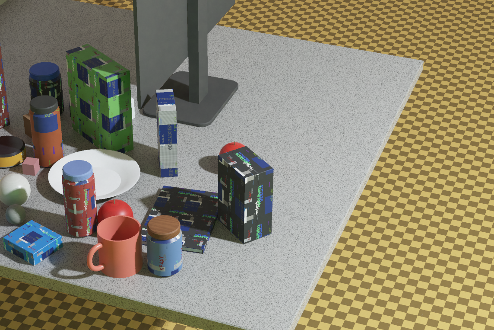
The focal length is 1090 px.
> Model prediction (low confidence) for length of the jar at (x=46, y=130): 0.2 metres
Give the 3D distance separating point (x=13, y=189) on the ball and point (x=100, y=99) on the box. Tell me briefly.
Close to 0.28 metres.
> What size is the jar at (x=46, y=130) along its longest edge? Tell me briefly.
Around 0.16 metres long.
